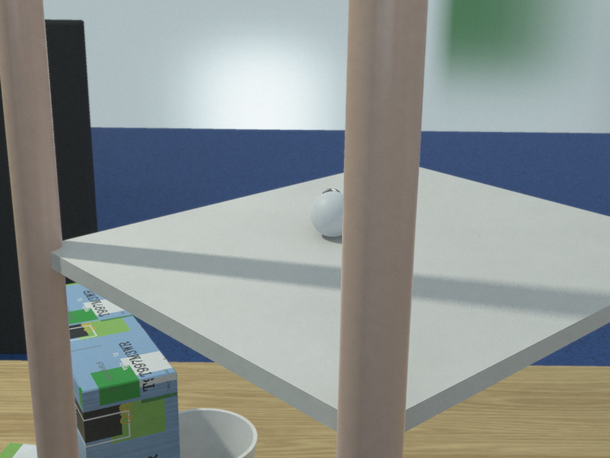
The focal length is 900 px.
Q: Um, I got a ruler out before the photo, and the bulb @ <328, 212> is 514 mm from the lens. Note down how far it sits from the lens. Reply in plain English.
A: Seen from the camera, the bulb @ <328, 212> lies at a depth of 514 mm.
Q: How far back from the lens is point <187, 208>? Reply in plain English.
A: Point <187, 208> is at a depth of 4297 mm.
